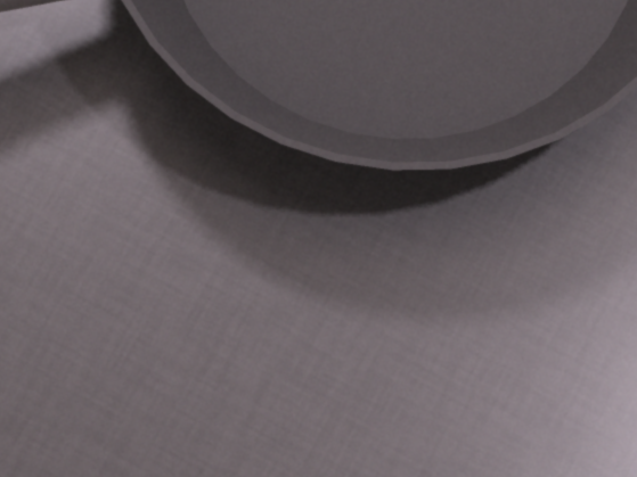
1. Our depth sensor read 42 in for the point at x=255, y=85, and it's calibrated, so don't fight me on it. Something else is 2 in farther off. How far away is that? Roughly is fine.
44 in
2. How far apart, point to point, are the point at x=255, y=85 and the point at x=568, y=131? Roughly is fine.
5 in
